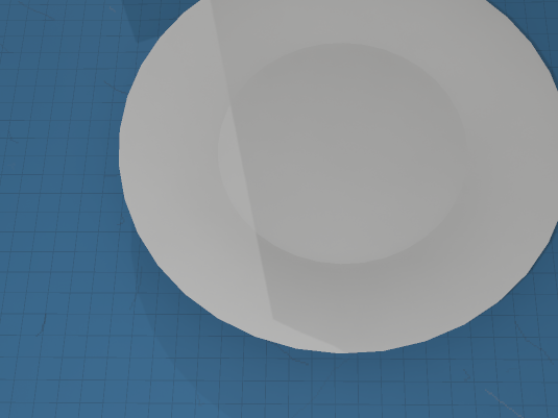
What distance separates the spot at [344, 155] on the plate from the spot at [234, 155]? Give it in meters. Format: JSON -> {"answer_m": 0.052}
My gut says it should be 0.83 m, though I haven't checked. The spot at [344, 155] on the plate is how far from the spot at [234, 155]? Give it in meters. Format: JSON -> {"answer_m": 0.052}
